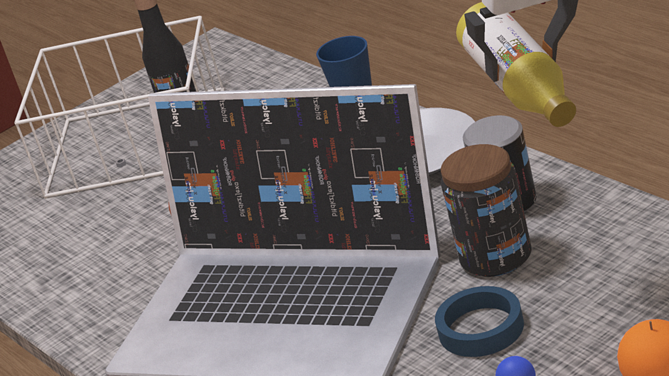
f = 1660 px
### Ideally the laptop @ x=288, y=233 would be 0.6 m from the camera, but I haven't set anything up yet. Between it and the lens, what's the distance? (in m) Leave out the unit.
2.1

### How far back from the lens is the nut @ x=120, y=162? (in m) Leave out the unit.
2.4

